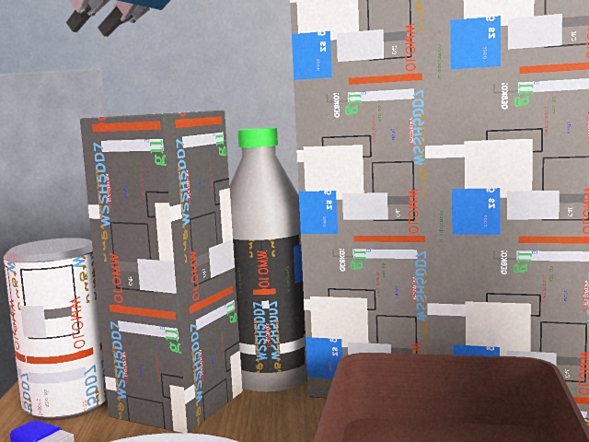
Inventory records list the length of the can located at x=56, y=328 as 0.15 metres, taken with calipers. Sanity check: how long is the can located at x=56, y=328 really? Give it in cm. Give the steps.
True span: about 15.0 cm (your figure)
Answer: 15.0 cm
